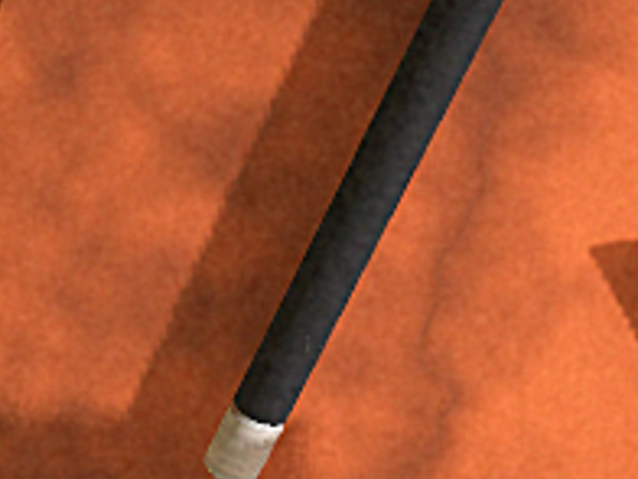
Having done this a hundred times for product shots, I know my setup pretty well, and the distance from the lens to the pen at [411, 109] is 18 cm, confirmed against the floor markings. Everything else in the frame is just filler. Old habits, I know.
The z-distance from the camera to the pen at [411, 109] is 18 cm.
